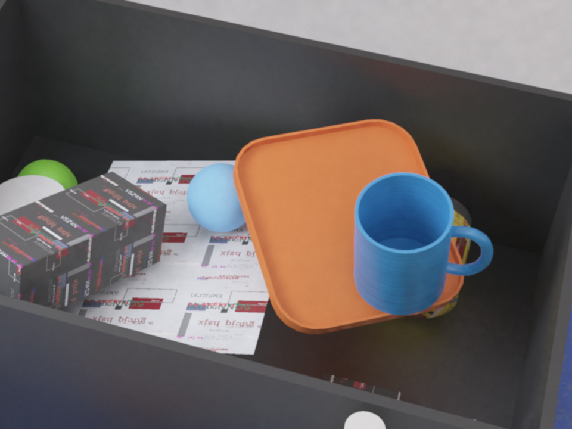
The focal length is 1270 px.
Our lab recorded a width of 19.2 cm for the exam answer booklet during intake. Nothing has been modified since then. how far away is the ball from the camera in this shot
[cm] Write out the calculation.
True span ≈ 5.0 cm
Opposite edges: (187, 204), (236, 194)
Span in the image = √((236 − 187)² + (204 − 194)²) = 50 px
Depth = focal length × true span ÷ span in the image = 1270 × 5.0 ÷ 50 = 127.0 cm
